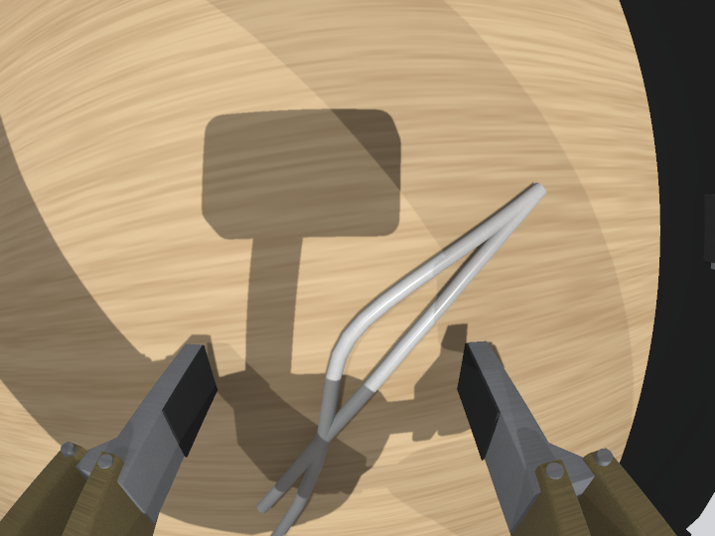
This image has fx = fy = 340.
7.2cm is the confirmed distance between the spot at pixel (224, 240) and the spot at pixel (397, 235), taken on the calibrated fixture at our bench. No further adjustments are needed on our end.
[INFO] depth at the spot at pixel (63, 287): 13cm
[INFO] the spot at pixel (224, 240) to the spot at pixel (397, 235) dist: 7.2cm
